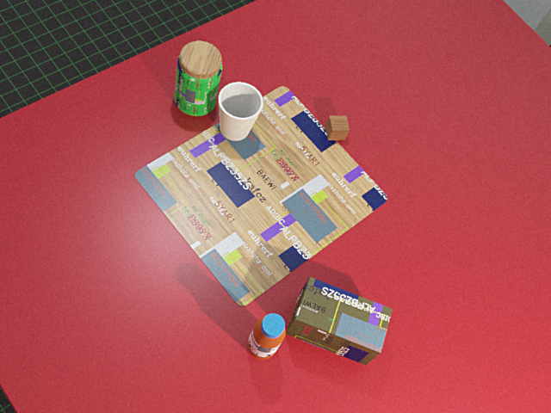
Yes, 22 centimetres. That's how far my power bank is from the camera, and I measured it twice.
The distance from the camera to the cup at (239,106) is 115.3 centimetres.
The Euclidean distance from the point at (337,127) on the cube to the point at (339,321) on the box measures 34.8 centimetres.
